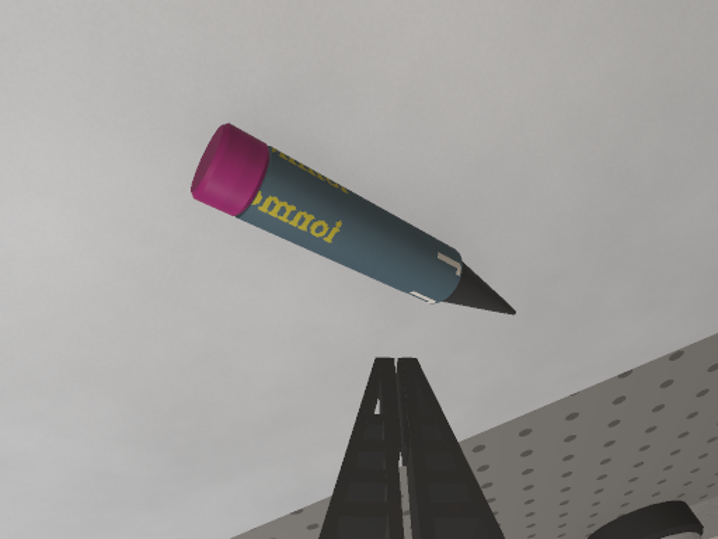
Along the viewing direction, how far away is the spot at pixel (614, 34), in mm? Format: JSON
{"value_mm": 102}
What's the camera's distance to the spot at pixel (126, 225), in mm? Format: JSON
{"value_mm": 107}
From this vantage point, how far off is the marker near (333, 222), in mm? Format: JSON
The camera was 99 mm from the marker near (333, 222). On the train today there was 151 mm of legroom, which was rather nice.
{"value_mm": 99}
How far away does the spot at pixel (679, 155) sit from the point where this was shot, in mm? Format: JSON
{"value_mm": 129}
